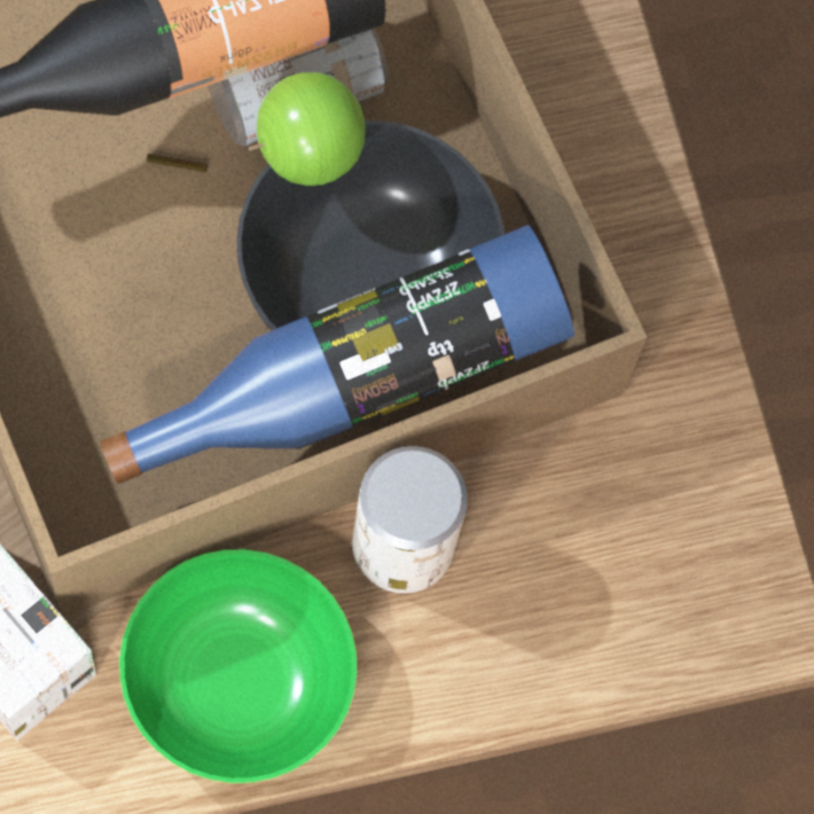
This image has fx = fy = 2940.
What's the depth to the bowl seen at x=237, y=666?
About 1.9 m

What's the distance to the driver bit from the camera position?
About 2 m

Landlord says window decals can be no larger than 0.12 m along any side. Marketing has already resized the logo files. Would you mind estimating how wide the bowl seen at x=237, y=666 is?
About 0.15 m

